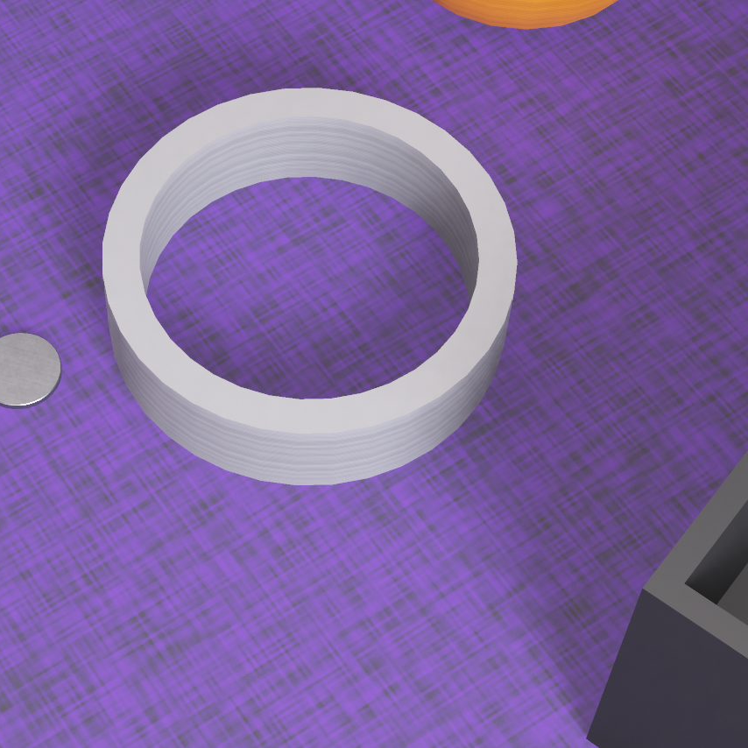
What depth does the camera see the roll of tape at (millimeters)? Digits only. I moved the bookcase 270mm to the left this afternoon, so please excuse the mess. 500
